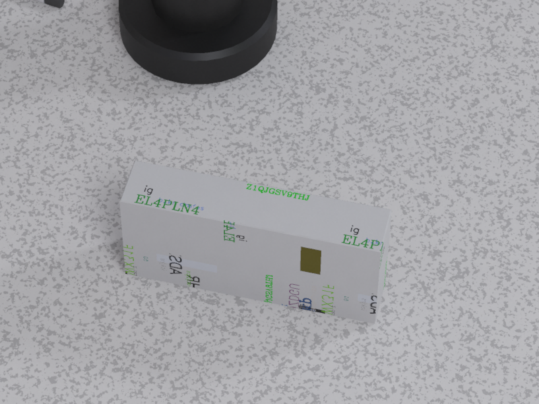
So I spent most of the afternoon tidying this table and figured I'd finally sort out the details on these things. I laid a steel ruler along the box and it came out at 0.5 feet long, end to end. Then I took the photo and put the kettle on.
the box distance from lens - 3.8 feet
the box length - 0.5 feet
